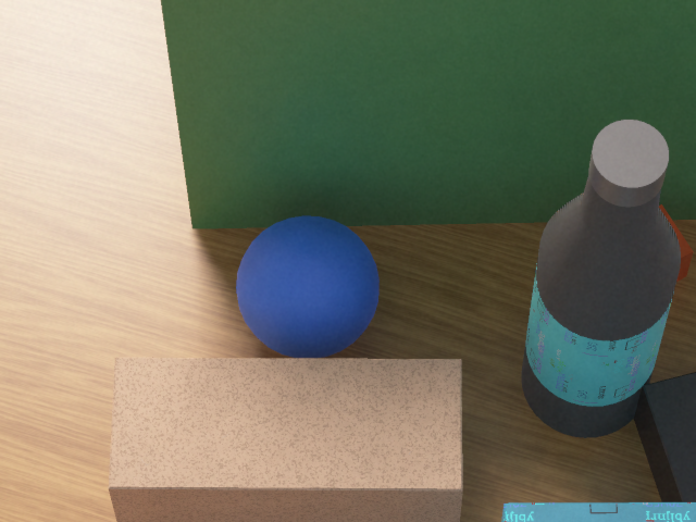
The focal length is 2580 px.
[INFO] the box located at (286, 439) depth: 1135 mm
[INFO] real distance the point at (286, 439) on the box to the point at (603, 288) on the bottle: 163 mm
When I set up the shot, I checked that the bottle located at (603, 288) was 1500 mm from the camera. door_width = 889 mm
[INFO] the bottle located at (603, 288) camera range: 1500 mm
